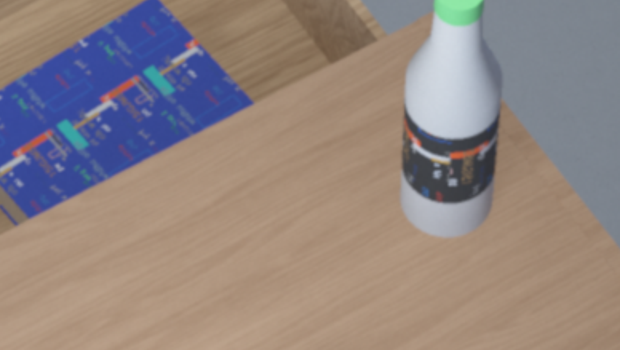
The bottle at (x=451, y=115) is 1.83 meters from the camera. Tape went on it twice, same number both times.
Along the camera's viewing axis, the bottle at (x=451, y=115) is 1.83 meters out.
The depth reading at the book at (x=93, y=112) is 2.06 meters.
